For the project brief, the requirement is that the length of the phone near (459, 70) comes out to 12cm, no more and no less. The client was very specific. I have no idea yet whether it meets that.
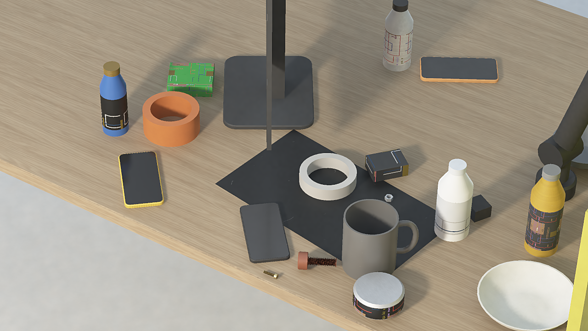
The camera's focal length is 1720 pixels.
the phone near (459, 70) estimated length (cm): 15
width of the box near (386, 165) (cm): 7
